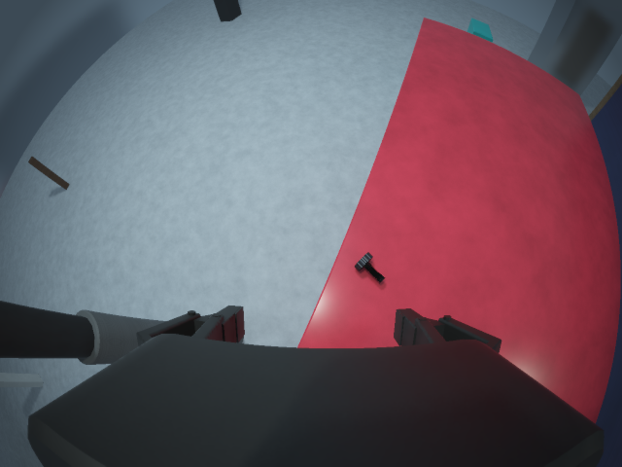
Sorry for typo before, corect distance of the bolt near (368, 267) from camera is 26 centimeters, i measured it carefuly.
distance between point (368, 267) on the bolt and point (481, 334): 17.5 centimeters
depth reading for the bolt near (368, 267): 26 centimeters
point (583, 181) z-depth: 28.5 centimeters
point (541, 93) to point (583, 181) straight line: 24.6 centimeters
